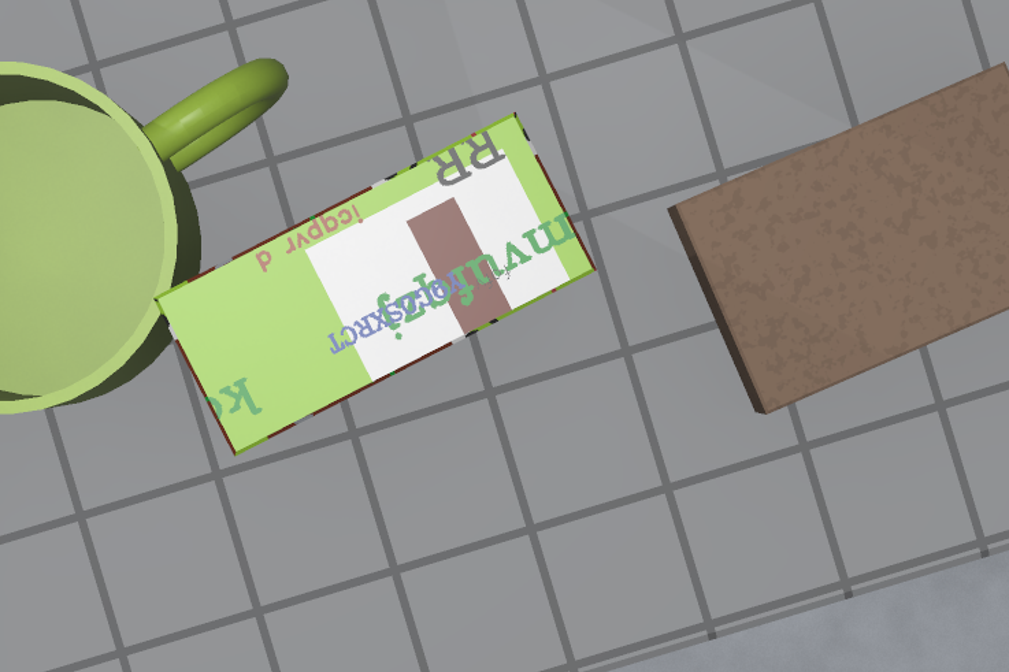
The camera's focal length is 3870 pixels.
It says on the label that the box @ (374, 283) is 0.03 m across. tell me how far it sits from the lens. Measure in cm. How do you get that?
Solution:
Actual size = 3.0 cm (given)
Endpoints: (334, 204), (415, 362)
Size in the image = sqrt((415 - 334)^2 + (362 - 204)^2) = 178 px
Depth = focal length * actual size / size in the image = 3870 * 3.0 / 178 = 65.2 cm
